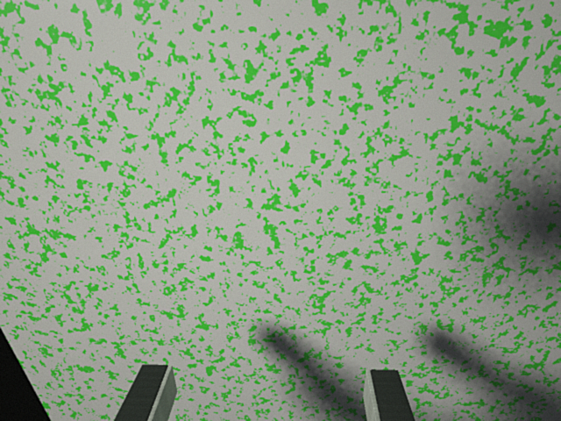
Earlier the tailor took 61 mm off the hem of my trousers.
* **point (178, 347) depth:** 202 mm
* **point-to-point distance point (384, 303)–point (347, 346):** 33 mm
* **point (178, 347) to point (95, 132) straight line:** 117 mm
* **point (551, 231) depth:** 169 mm
